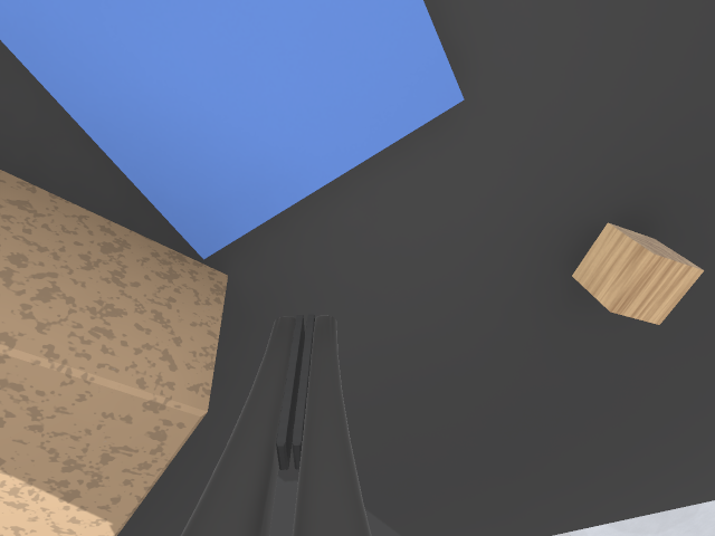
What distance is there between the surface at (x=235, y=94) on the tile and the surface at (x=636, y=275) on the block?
4.3 inches
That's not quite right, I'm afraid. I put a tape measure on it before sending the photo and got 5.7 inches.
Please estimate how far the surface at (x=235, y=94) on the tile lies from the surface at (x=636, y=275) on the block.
5.7 inches
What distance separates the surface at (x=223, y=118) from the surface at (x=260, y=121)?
0.4 inches
